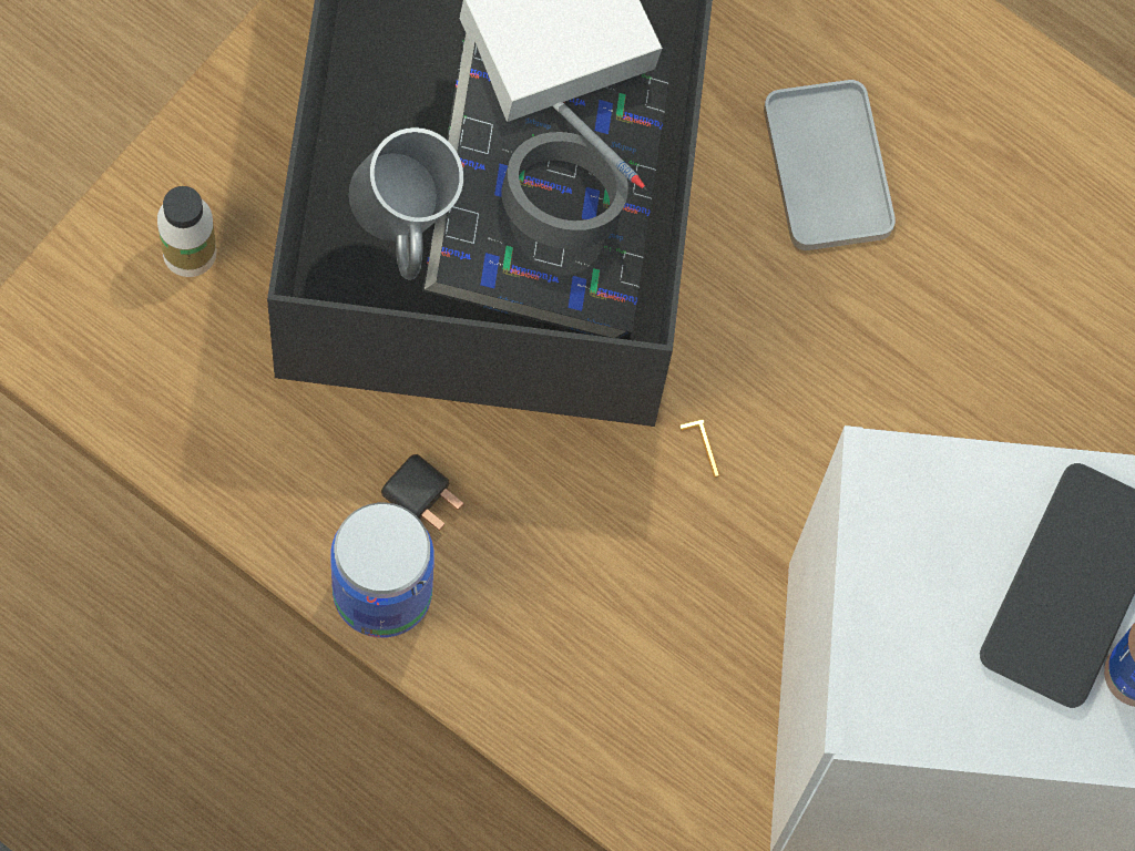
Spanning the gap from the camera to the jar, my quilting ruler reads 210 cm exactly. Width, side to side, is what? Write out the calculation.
Distance = 210.0 cm, as given
Endpoints: (331, 570), (432, 570)
Span in pixels = 432 - 331 = 101 px
Focal length ~ 3290 px
True span = distance * span in pixels / focal length = 210.0 * 101 / 3290 = 6.4 cm
